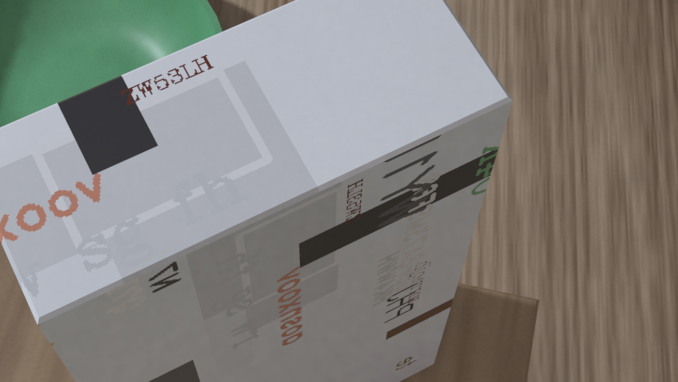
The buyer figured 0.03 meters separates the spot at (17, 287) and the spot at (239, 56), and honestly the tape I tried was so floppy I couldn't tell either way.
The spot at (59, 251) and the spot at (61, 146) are 0.02 meters apart.
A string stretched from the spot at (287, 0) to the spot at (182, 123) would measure 0.33 meters.
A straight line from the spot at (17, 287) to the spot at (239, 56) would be 0.19 meters long.
